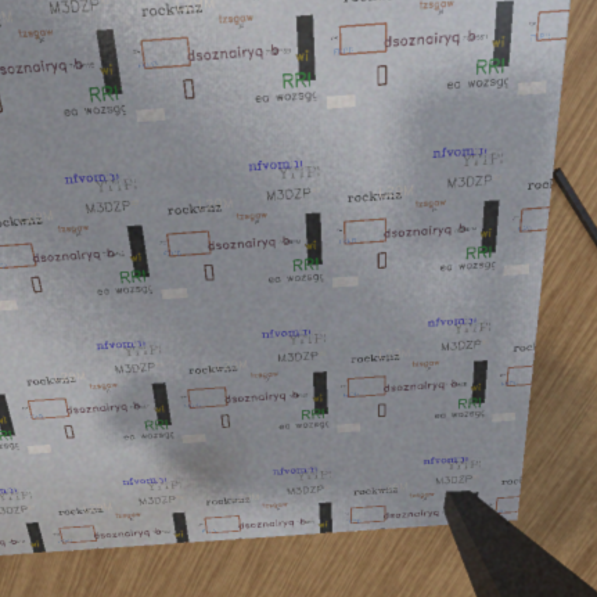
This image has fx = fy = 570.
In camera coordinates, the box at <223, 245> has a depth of 6.9 inches.
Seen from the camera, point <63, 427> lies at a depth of 7.6 inches.
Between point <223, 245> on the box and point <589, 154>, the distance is 5.9 inches.
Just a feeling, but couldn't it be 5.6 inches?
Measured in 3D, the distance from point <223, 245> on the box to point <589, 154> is 5.9 inches.
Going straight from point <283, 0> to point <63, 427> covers 6 inches.
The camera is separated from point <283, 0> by 6 inches.
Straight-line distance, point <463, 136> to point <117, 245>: 4.3 inches.
